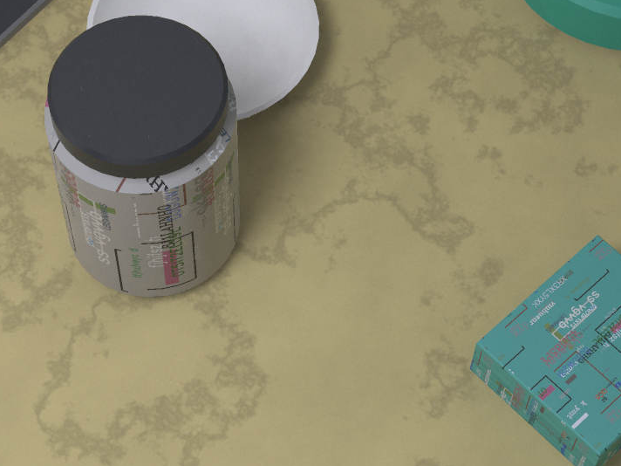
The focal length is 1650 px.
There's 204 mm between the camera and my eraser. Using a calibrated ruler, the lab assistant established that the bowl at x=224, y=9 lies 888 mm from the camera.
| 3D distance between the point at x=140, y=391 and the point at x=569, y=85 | 281 mm |
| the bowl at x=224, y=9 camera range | 888 mm |
